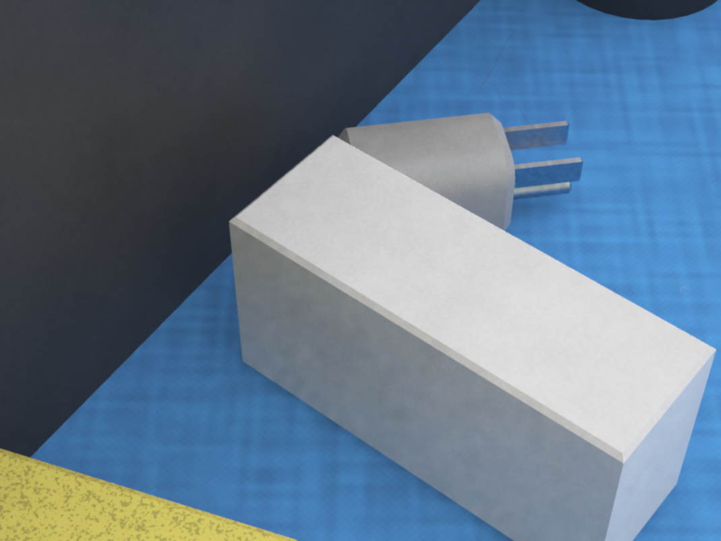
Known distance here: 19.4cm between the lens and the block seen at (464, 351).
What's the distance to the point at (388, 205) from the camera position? It's 21.2cm away.
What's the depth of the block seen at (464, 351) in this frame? 19.4cm.
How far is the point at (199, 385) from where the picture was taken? That's 23.4cm.
